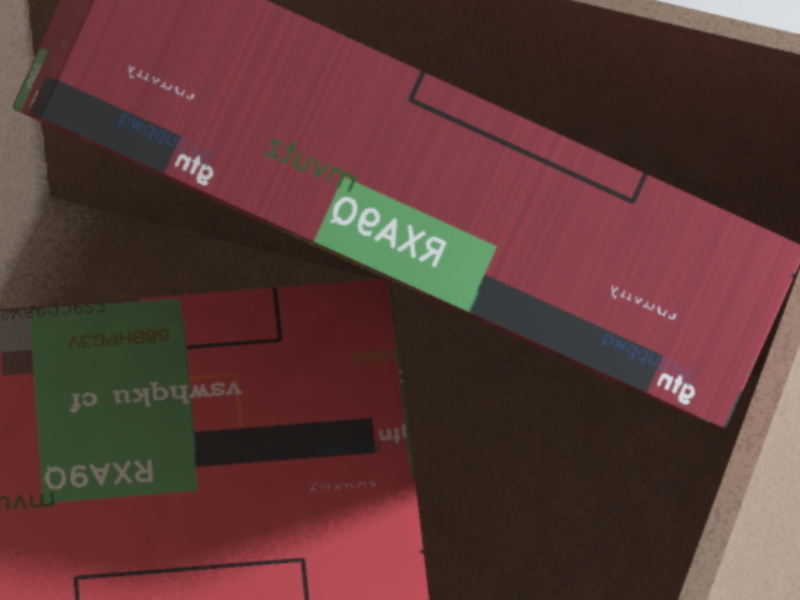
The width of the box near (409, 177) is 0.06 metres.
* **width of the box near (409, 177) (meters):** 0.06
